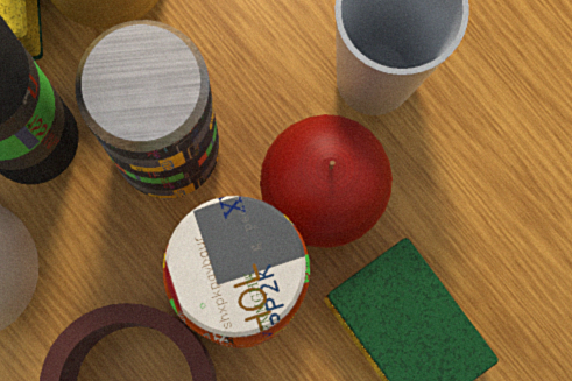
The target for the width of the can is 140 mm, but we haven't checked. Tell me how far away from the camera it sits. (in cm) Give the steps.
Physical span ≈ 6.2 cm
Edge pixels: (85, 120), (212, 99)
Span in pixels = √((212 − 85)² + (120 − 99)²) = 129 px
Focal length ≈ 840 px
Distance from the camera = focal length × physical span ÷ span in pixels = 840 × 6.2 ÷ 129 = 40.4 cm
